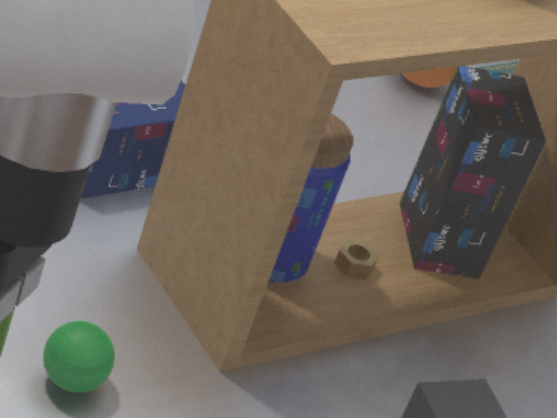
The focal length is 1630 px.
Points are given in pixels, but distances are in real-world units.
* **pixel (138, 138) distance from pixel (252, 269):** 0.23 metres
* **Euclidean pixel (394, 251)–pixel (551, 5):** 0.3 metres
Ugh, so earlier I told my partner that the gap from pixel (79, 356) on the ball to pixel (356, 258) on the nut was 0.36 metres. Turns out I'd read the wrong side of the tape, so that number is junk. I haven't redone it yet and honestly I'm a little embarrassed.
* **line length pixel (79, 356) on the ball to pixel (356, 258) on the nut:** 0.33 metres
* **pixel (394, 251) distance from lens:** 1.49 metres
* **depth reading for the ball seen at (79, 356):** 1.22 metres
